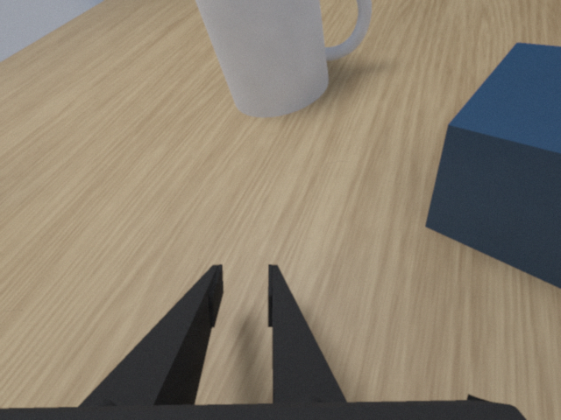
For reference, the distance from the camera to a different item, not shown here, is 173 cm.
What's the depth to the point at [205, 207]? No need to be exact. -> 20 cm
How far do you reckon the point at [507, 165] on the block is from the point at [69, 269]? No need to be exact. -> 23 cm
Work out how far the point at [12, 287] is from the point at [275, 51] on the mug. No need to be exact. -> 23 cm
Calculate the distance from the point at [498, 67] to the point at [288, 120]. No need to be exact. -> 14 cm
